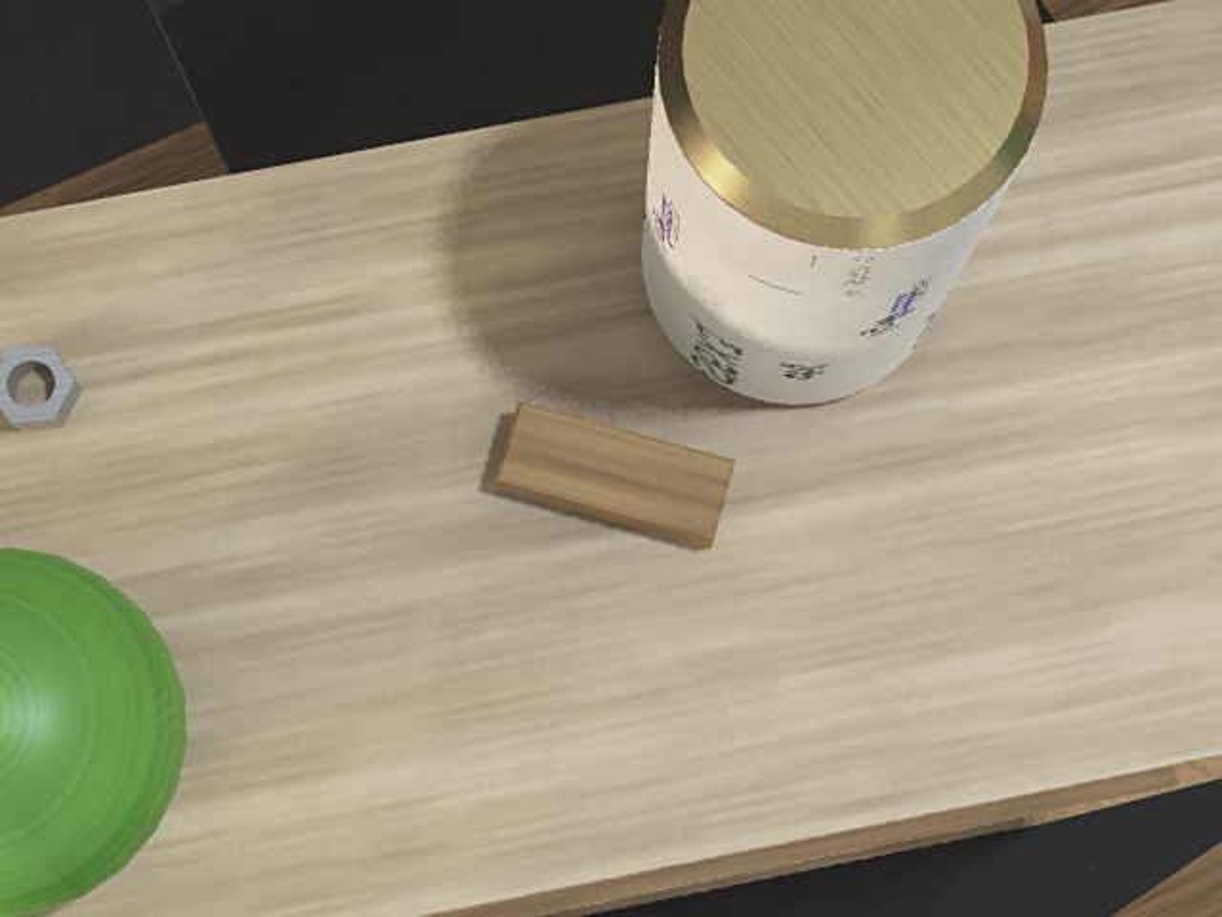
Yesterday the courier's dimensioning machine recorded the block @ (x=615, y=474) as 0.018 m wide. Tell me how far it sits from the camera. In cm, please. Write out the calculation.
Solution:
Actual size = 1.8 cm (your figure)
Edges: (602, 516), (626, 431)
Size in the image = sqrt((626 - 602)^2 + (516 - 431)^2) = 88 px
Focal length ≈ 2300 px
Distance = focal length * actual size / size in the image = 2300 * 1.8 / 88 = 47.0 cm
